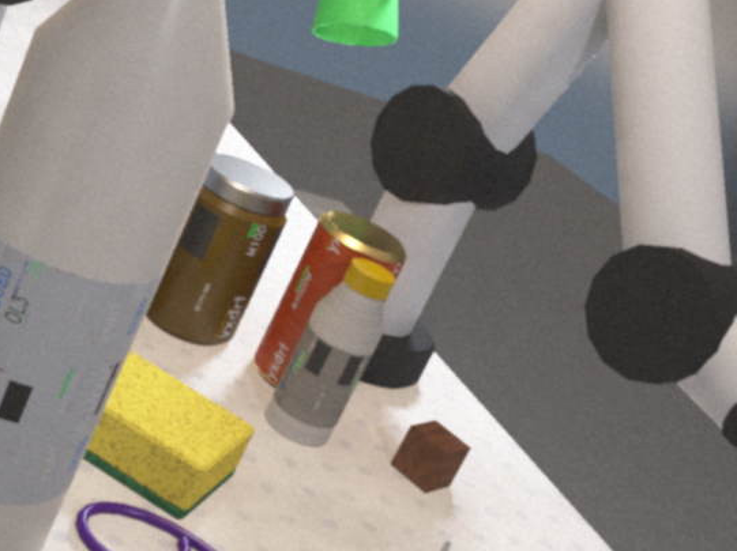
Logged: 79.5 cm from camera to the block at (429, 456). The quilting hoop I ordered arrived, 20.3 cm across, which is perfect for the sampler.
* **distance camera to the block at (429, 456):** 79.5 cm
